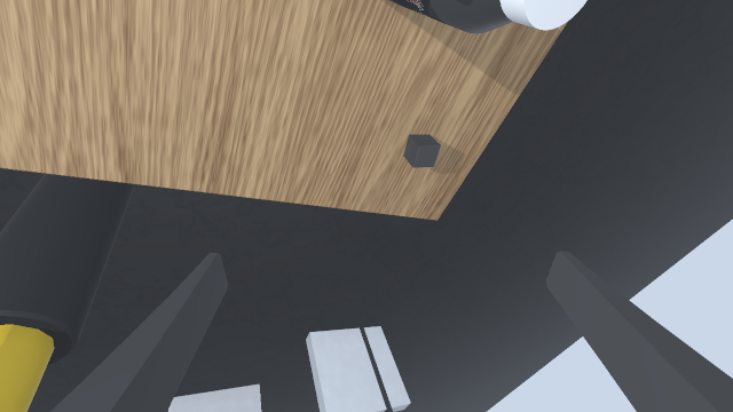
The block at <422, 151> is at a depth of 269 mm.
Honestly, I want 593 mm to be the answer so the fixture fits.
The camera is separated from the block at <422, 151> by 269 mm.
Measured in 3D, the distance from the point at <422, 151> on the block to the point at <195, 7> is 183 mm.
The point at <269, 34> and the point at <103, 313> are 1570 mm apart.
